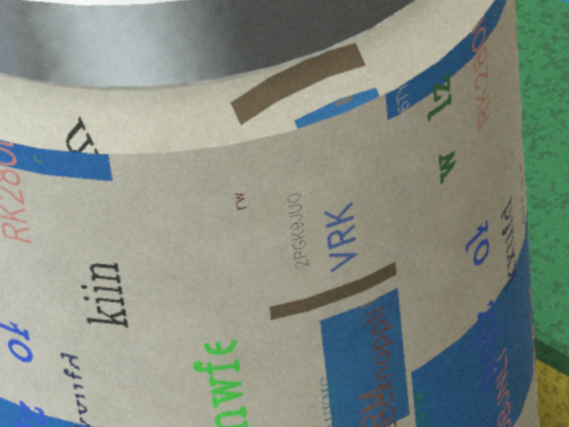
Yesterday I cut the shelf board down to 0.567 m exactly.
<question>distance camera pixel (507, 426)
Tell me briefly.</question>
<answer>Approximately 0.393 m.</answer>
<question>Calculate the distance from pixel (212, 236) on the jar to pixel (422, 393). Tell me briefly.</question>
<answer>Estimated: 0.042 m.</answer>
